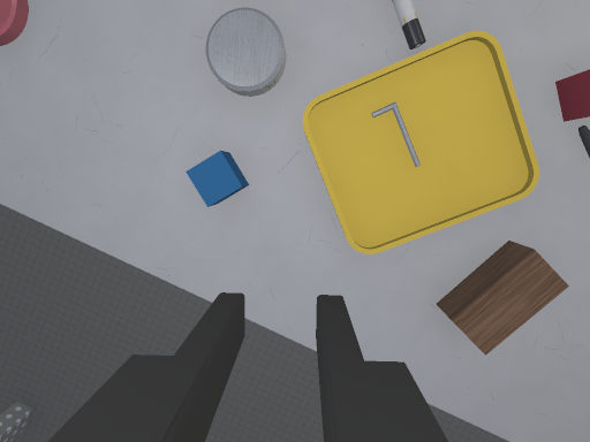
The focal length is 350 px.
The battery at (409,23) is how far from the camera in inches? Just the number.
14.9
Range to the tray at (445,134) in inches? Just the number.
16
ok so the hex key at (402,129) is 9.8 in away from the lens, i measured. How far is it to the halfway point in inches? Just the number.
4.9
